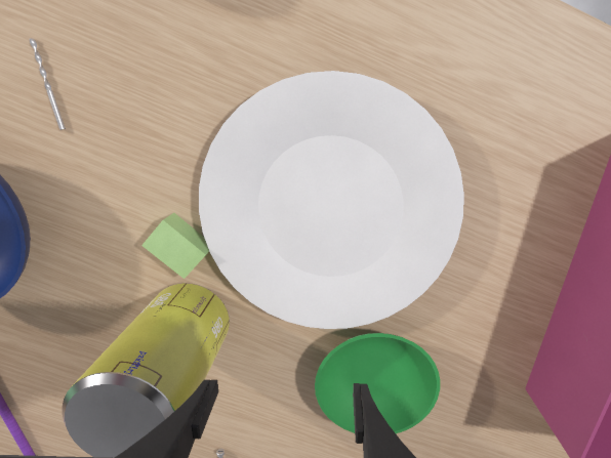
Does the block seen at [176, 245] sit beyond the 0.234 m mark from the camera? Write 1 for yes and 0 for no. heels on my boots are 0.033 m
1
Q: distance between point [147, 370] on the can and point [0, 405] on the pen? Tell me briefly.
Roughly 0.258 m in a straight line.
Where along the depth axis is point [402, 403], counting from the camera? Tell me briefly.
The depth is 0.341 m.
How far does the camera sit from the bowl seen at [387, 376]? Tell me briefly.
The camera is 0.342 m from the bowl seen at [387, 376].
